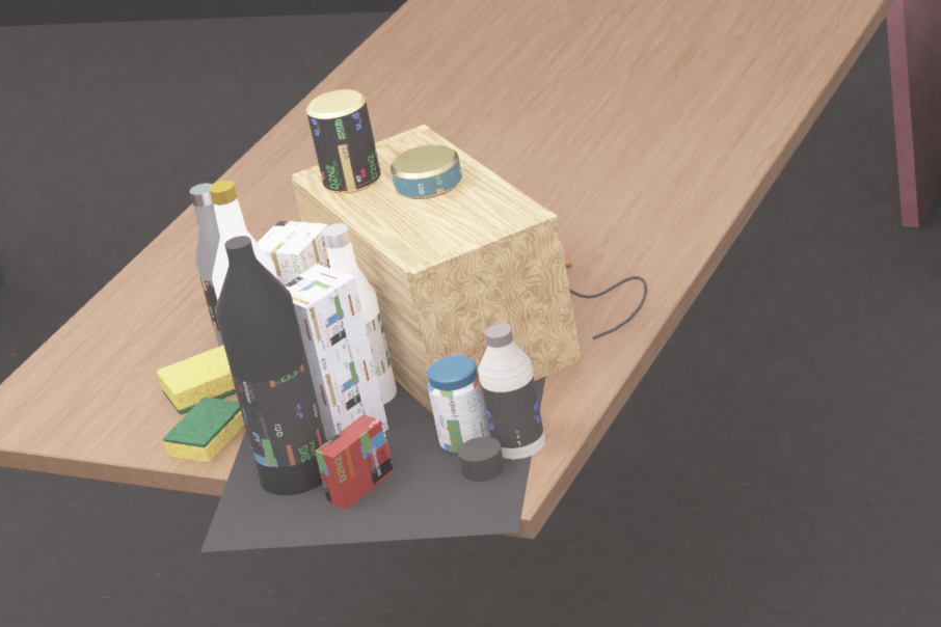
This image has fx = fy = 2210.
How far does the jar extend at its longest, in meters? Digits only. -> 0.1
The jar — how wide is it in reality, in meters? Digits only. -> 0.06
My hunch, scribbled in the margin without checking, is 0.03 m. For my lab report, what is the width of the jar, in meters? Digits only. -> 0.06
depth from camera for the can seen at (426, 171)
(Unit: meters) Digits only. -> 2.67
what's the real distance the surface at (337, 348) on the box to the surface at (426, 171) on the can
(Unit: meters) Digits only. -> 0.27
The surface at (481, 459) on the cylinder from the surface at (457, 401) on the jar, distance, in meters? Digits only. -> 0.07
